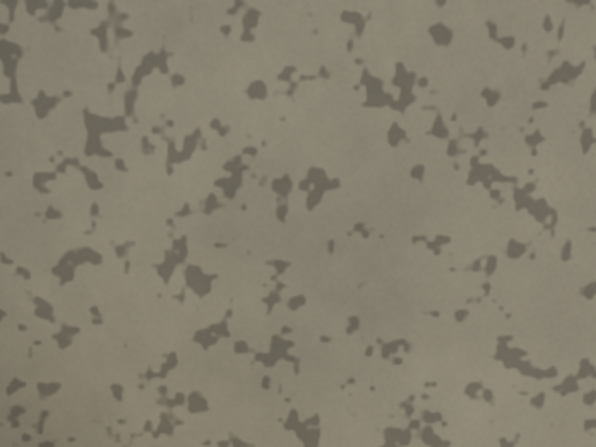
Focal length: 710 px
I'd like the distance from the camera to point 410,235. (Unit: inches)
6.5
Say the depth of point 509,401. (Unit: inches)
6.9
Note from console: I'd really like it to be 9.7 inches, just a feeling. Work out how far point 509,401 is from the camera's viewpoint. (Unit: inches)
6.9
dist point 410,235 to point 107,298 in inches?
2.8
